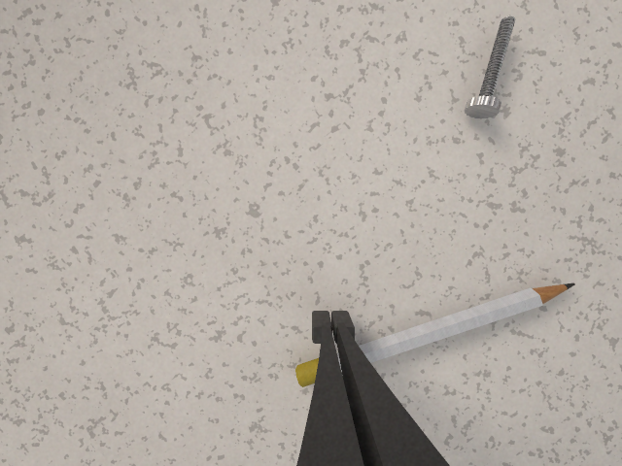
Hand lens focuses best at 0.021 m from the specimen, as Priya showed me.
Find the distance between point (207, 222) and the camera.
0.139 m or so.
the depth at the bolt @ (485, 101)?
Maybe 0.121 m.
